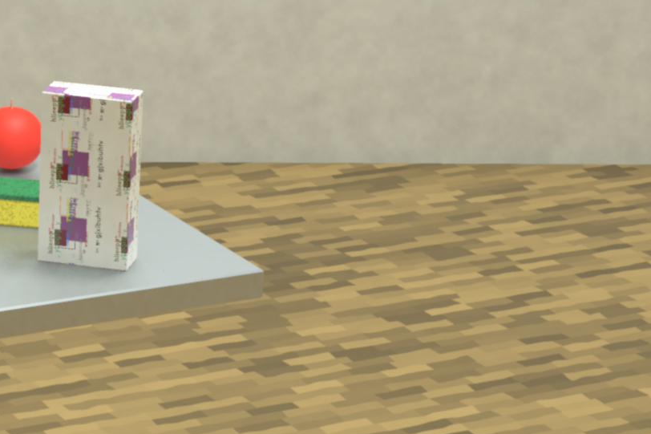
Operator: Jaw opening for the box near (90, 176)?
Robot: Around 0.1 m.
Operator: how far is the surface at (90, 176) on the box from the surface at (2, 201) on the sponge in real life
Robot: Around 0.16 m.
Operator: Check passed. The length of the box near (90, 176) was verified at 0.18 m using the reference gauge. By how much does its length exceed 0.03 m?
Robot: 0.15 m.
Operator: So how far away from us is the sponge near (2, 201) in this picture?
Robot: Around 2.63 m.
